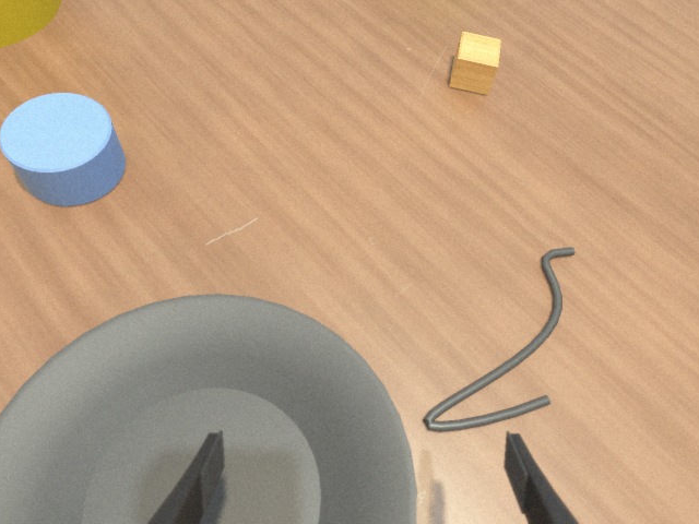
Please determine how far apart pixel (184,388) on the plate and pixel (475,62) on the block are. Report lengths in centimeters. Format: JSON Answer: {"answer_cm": 21.6}
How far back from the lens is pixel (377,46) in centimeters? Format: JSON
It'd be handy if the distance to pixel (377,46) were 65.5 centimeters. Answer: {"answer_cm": 33.4}
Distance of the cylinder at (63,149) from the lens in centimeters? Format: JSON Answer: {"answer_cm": 24.8}
